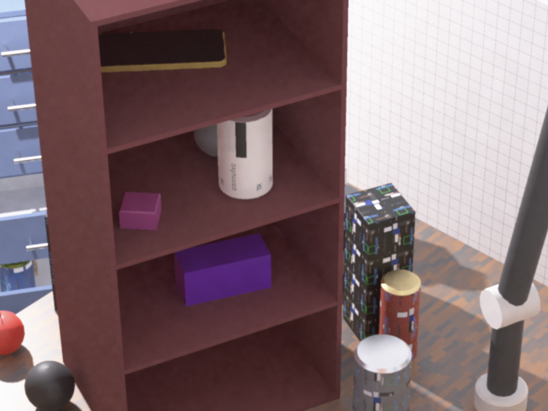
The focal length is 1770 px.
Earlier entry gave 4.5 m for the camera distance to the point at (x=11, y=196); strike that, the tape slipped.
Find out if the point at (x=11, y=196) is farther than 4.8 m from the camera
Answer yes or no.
no
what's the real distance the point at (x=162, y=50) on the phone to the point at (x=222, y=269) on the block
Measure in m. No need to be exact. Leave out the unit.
0.3
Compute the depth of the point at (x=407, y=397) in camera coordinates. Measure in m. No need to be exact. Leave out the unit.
2.3
